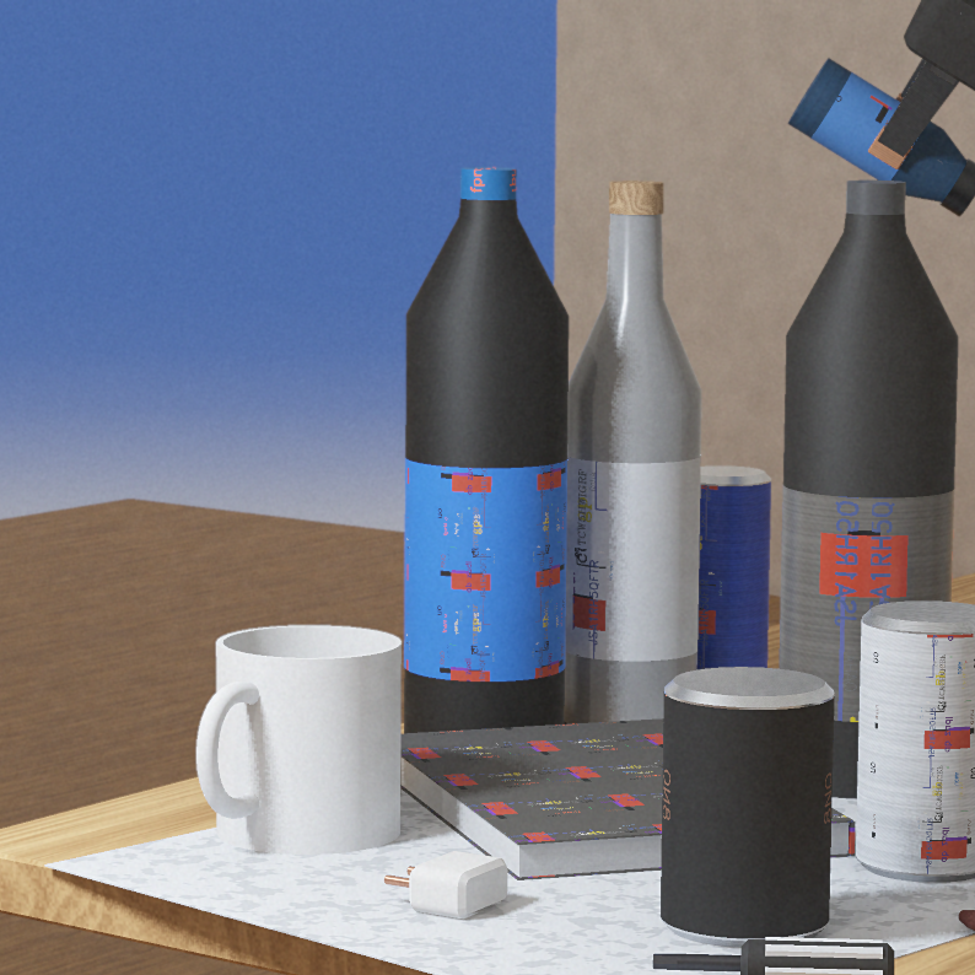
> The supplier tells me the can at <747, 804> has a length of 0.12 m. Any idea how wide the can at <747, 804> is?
0.07 m.
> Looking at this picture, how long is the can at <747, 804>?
0.12 m.
